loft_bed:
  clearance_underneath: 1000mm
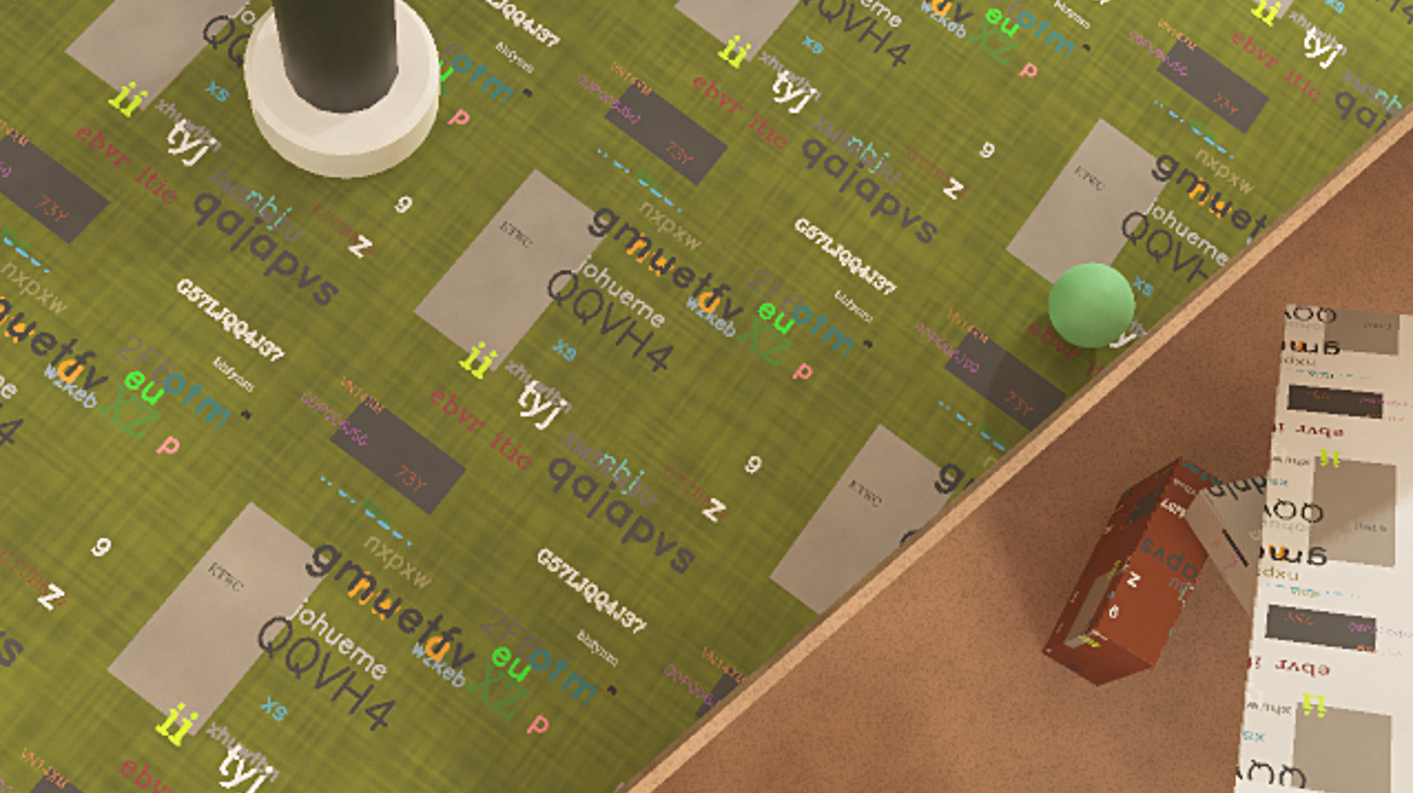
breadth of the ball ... 38mm
